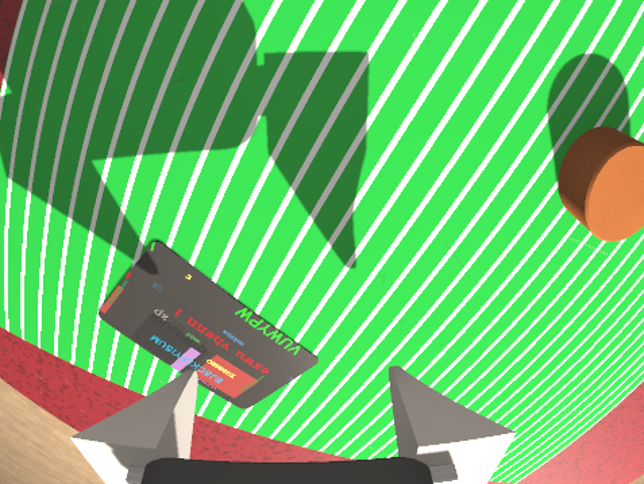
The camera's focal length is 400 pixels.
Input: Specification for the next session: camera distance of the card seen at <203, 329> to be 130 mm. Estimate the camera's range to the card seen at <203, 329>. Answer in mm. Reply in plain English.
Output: Relative to the camera, the card seen at <203, 329> sits at a depth of 159 mm.
